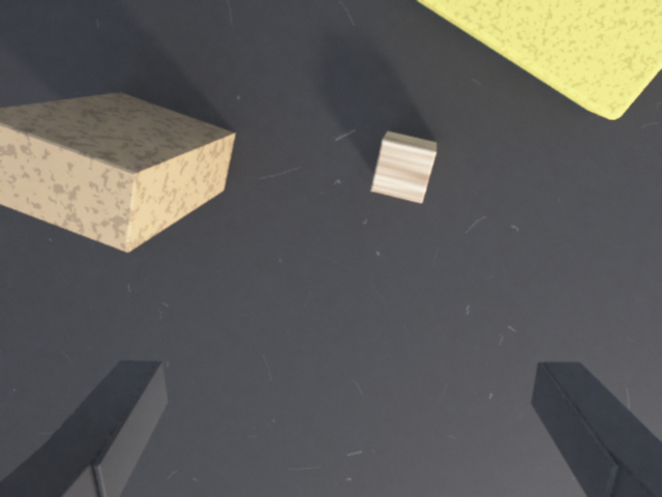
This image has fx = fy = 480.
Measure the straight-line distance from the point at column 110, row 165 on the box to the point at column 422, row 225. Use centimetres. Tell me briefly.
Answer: About 15.4 centimeters, straight-line.
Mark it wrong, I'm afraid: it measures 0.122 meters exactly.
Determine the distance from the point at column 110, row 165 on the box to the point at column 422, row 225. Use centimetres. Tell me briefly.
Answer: It's 12.2 centimeters, as stated.
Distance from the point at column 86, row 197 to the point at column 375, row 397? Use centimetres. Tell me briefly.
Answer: Straight line: 16.4 centimeters.
